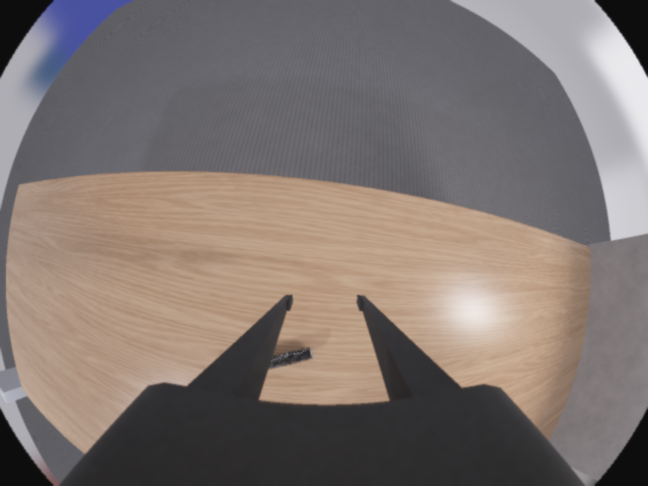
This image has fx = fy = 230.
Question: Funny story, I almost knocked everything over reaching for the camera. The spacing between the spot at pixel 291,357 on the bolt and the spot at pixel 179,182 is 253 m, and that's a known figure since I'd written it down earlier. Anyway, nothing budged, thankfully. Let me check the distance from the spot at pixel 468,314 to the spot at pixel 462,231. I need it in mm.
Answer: 117 mm

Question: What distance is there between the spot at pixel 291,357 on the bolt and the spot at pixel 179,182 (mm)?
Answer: Roughly 253 mm. The 253 m figure must have the wrong number or unit.

